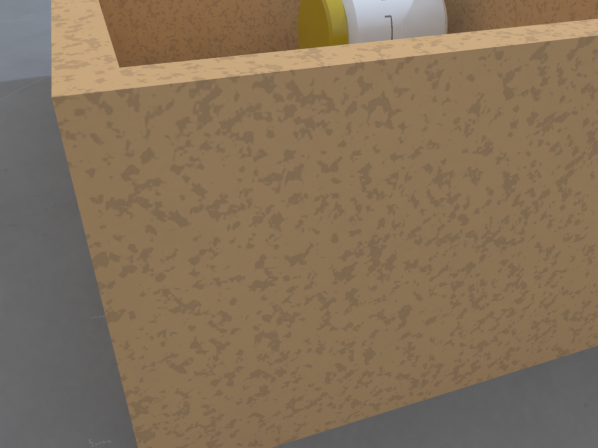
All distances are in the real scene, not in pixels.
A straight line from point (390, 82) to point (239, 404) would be 10 cm long.
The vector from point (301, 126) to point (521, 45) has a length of 6 cm.
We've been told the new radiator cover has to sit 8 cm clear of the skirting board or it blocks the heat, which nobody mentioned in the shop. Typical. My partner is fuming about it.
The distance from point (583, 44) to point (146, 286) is 12 cm.
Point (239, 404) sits 16 cm from the camera.
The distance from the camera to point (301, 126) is 12 cm.
